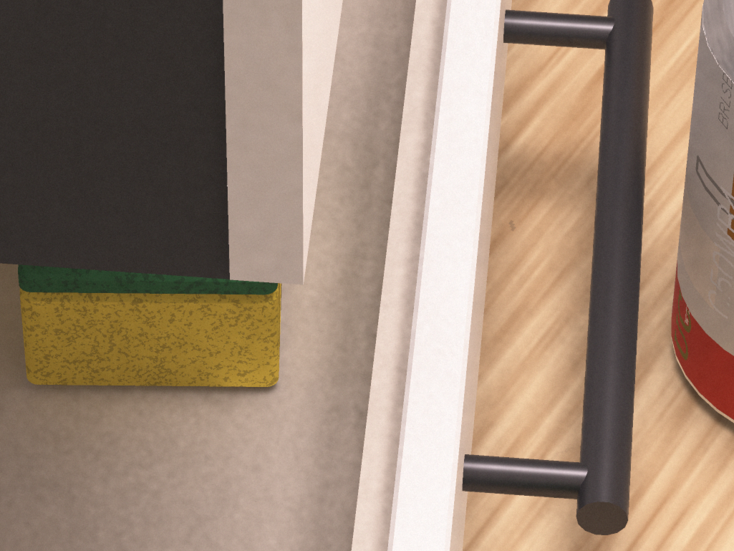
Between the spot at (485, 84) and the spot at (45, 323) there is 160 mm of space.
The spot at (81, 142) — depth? 789 mm.
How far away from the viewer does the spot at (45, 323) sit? 1139 mm.
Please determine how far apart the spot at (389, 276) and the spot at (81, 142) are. 288 mm.
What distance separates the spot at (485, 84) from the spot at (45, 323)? 160 mm.
